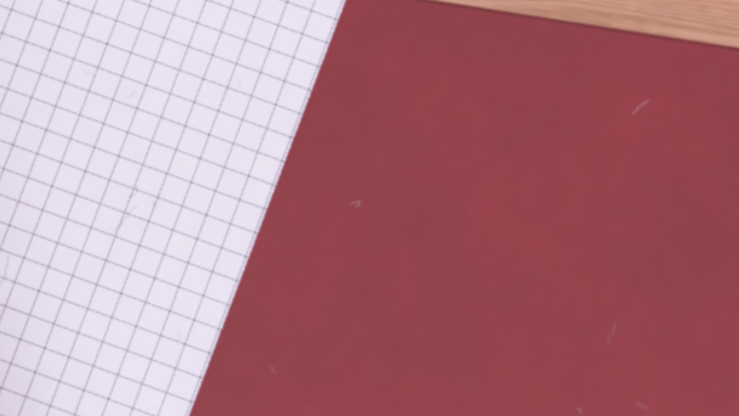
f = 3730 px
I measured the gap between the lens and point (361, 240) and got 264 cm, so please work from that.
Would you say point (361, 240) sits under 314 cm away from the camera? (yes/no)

yes

